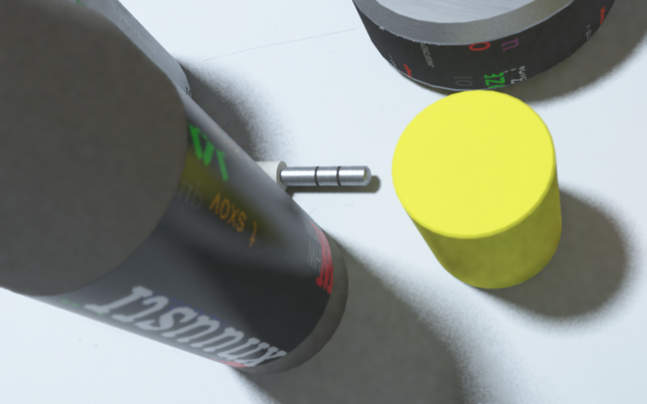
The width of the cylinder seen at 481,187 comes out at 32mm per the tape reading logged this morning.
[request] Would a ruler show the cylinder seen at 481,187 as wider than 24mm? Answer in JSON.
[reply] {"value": true}
